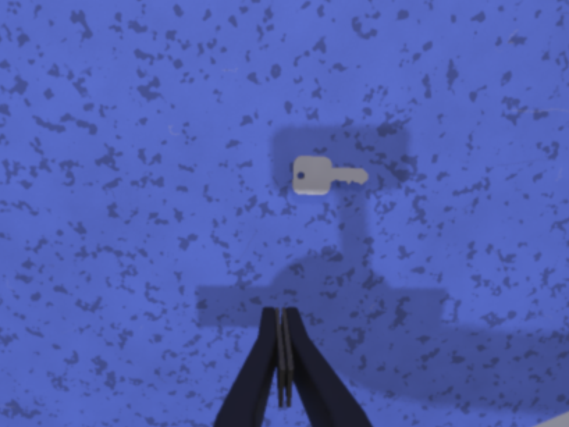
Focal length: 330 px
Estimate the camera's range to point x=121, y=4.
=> ~0.147 meters
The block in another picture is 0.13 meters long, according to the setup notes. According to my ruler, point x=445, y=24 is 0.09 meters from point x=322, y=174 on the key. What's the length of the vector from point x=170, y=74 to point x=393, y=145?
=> ~0.115 meters
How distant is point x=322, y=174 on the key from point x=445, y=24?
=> 0.09 meters
